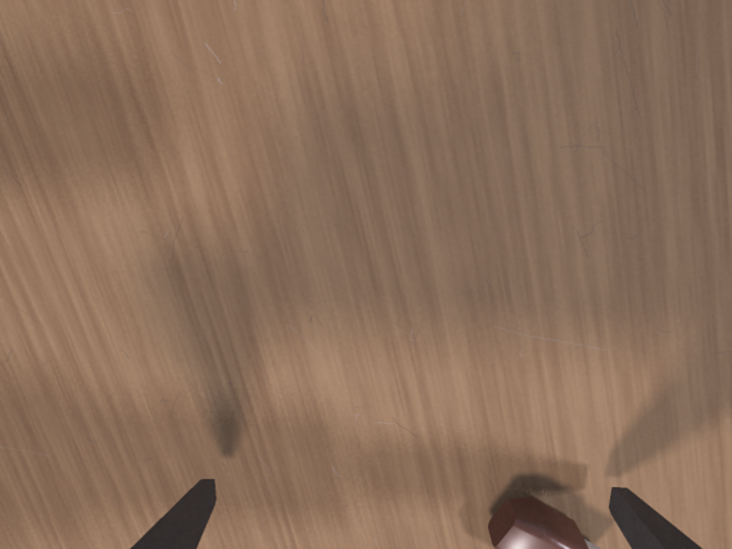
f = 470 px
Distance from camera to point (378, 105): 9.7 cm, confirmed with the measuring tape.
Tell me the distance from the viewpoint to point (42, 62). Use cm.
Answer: It's 9.8 cm away.
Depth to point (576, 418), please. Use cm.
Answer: 11.1 cm.
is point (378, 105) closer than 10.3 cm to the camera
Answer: Yes.
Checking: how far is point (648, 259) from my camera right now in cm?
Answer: The depth is 10.2 cm.
